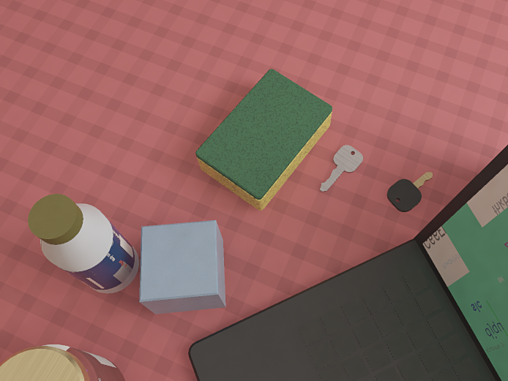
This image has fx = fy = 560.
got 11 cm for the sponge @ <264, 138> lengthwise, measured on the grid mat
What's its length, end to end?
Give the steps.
Real size ≈ 11.0 cm (from the question)
There's nothing to calculate: the length is 11.0 cm.
